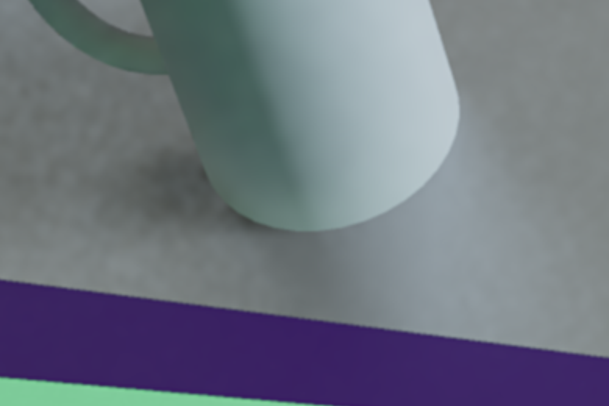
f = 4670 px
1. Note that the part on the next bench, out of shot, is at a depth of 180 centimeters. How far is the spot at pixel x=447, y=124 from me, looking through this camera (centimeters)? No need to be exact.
~117 centimeters
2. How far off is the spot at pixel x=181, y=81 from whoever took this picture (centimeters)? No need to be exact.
~114 centimeters
